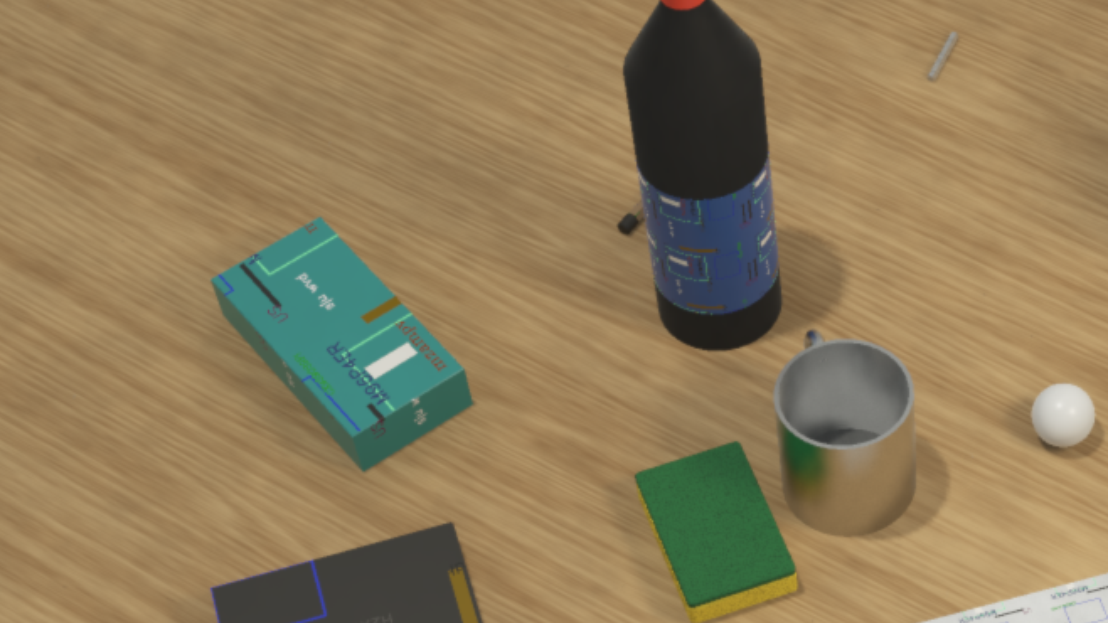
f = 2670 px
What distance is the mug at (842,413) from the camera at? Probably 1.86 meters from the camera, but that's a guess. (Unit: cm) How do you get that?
Actual span ≈ 13.0 cm
Opposite edges: (841, 339), (848, 536)
Span in pixels = √((848 - 841)² + (536 - 339)²) = 197 px
Depth = focal length × actual span / span in pixels = 2670 × 13.0 / 197 = 176.2 cm
